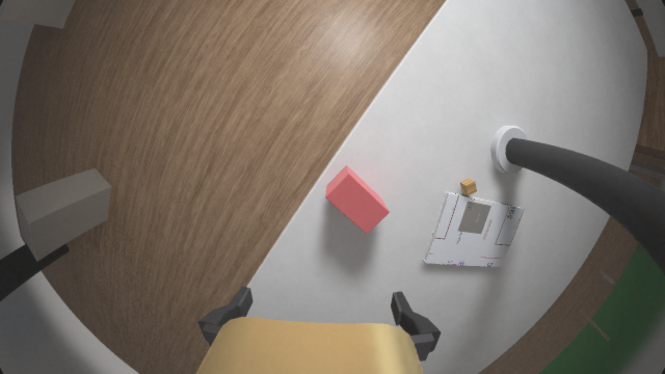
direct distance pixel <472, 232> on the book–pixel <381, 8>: 1039 millimetres
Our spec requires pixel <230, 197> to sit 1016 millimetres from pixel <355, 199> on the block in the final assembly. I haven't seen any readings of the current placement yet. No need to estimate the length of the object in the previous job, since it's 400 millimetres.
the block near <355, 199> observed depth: 313 millimetres
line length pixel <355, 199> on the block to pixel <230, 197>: 975 millimetres
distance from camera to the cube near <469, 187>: 352 millimetres
